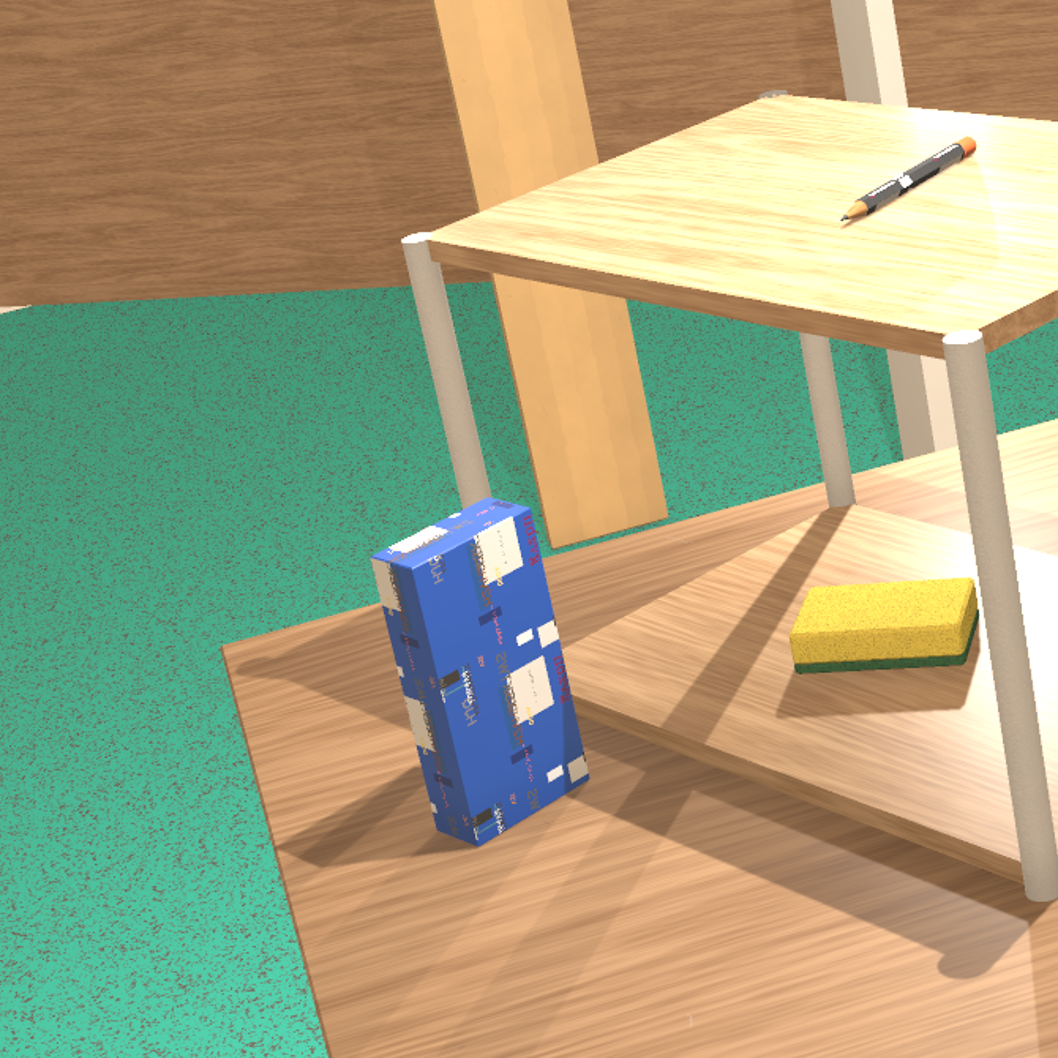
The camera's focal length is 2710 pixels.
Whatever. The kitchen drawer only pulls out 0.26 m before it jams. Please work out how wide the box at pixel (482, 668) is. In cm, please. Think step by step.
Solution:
Distance from the camera ~ 152.8 cm
Edges: (403, 691), (560, 653)
Apparent size = sqrt((560 - 403)**2 + (691 - 653)**2) = 162 px
Real size = distance from the camera * apparent size / focal length = 152.8 * 162 / 2710 = 9.1 cm
